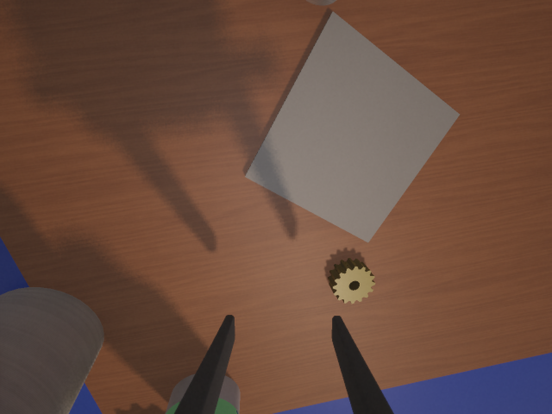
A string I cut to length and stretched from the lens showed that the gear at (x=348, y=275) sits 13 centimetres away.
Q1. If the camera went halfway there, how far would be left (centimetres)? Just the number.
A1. 6.5

